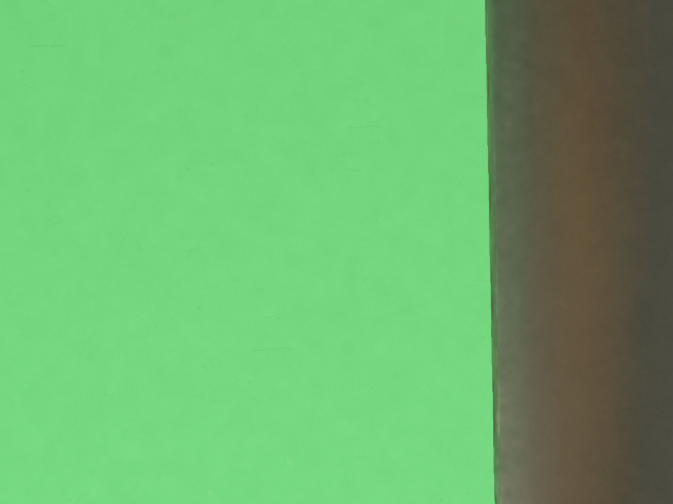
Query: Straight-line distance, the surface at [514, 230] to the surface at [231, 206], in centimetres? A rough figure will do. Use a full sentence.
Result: Between the surface at [514, 230] and the surface at [231, 206], the distance is 177 cm.
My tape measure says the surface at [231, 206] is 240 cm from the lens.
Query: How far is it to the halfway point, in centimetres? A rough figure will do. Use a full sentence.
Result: It works out to 120 cm.
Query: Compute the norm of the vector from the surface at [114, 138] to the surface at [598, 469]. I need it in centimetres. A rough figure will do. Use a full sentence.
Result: The 3D distance between the surface at [114, 138] and the surface at [598, 469] comes to 178 cm.
